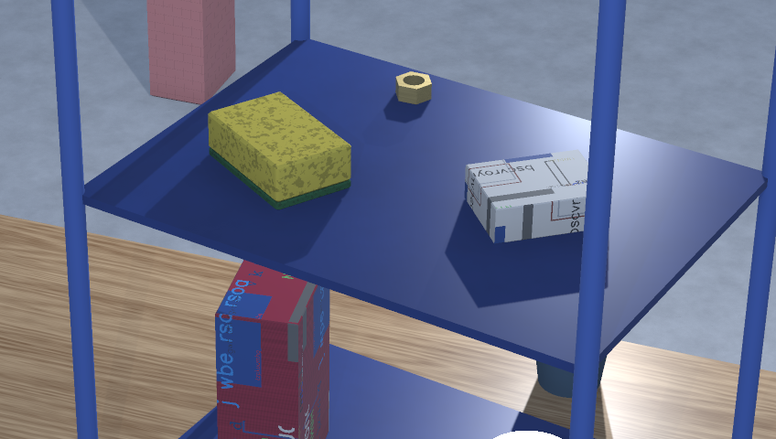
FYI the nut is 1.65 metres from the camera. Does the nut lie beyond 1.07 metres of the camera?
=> Yes.
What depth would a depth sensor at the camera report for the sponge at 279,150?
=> Around 1.53 metres.
